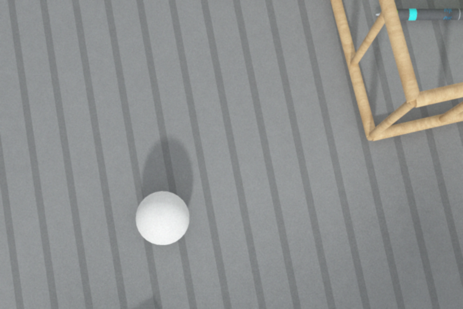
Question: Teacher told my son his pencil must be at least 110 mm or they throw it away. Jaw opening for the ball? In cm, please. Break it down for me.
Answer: Depth: about 40.5 cm
Endpoints: (136, 217), (189, 217)
Span in the image = 189 - 136 = 53 px
Focal length: about 630 px
True span = depth * span in the image / focal length = 40.5 * 53 / 630 = 3.4 cm
